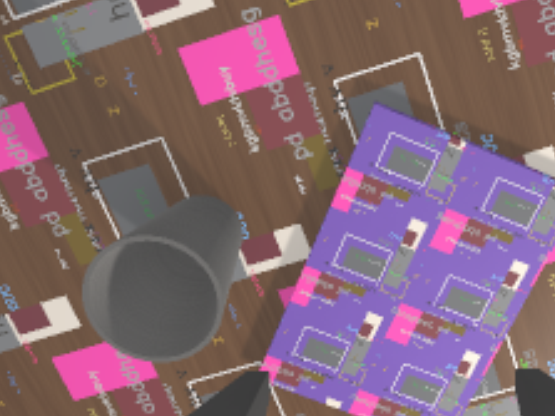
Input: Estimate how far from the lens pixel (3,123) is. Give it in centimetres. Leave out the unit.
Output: 45.4
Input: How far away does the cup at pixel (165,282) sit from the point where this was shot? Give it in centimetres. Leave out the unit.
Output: 43.6
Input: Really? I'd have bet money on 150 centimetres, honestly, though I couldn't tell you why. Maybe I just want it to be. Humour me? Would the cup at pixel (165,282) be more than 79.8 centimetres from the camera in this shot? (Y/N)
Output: N
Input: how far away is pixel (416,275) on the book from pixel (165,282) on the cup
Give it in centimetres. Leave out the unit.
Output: 16.3
